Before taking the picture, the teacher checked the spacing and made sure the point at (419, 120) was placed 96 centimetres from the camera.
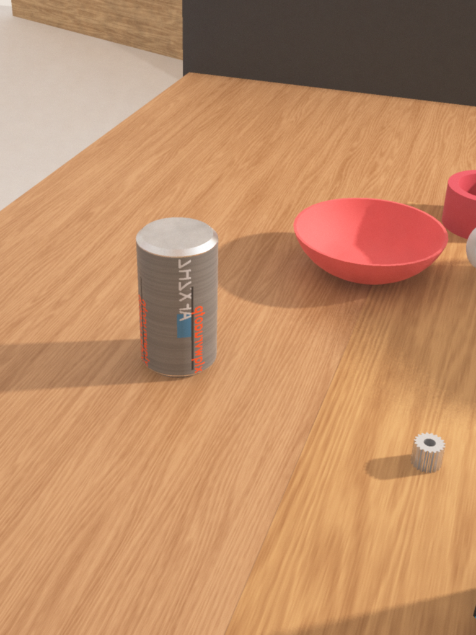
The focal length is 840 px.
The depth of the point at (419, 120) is 96 centimetres.
